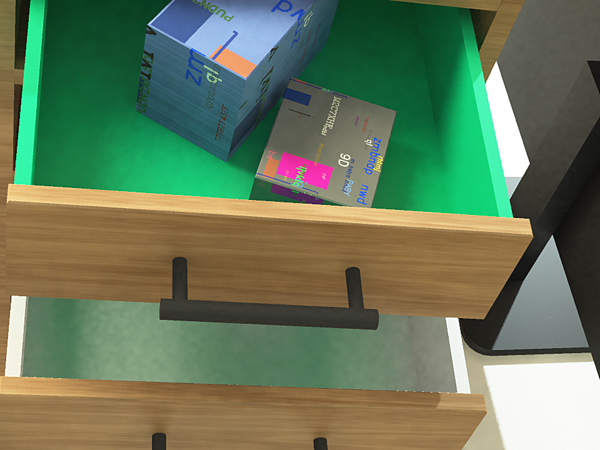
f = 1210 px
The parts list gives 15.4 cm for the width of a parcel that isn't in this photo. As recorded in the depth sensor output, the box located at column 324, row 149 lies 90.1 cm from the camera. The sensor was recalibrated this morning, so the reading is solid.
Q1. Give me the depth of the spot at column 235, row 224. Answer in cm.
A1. Depth: 76.6 centimetres.

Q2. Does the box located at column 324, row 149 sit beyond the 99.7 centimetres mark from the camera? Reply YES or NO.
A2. NO.

